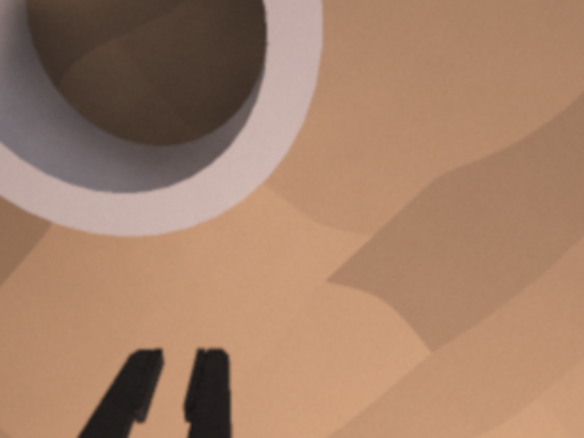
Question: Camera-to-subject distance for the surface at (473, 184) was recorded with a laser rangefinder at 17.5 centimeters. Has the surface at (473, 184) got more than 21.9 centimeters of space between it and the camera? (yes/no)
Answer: No

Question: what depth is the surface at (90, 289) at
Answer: 18.4 centimeters

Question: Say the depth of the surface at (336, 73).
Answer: 15.7 centimeters

